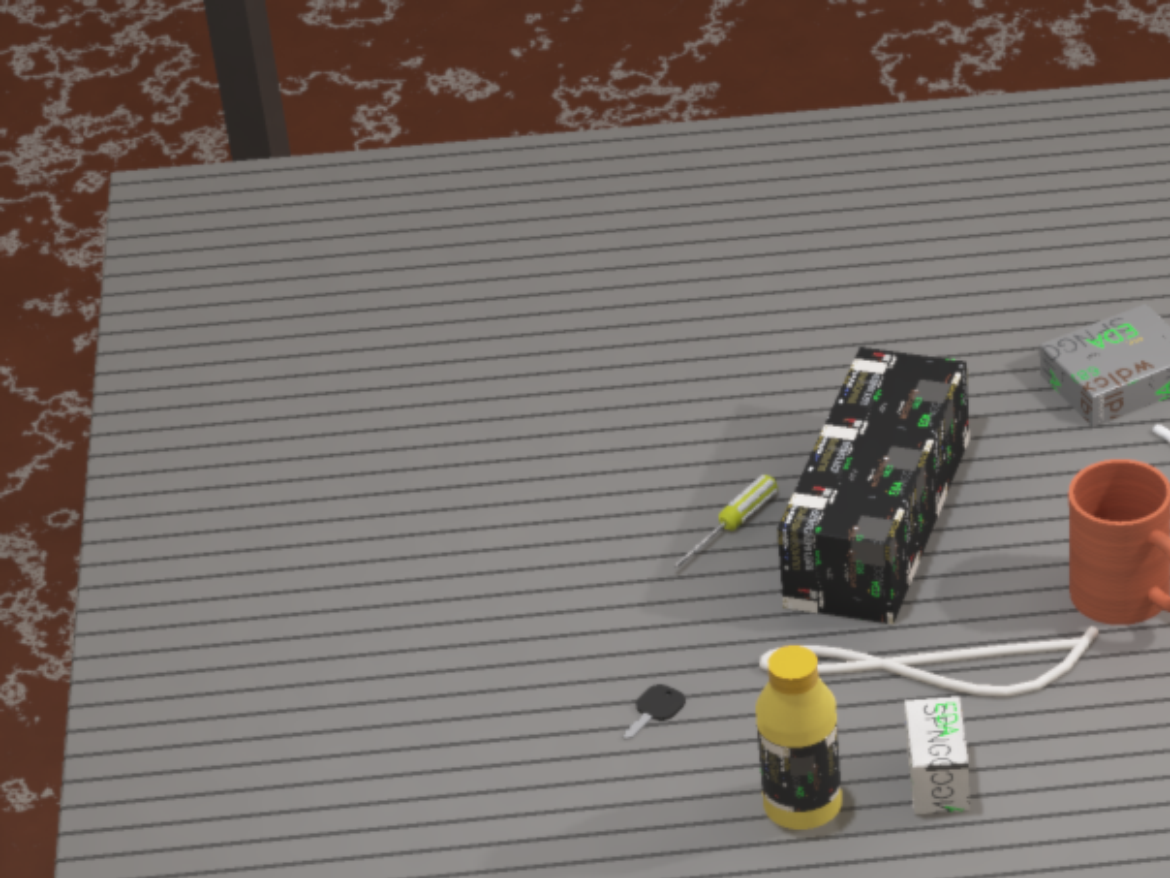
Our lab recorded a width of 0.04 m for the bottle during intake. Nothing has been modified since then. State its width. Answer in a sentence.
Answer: The span of the bottle from edge to edge is 0.04 m.
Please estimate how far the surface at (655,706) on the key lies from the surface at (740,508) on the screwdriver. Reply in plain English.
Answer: Straight-line distance, the surface at (655,706) on the key to the surface at (740,508) on the screwdriver: 0.16 m.
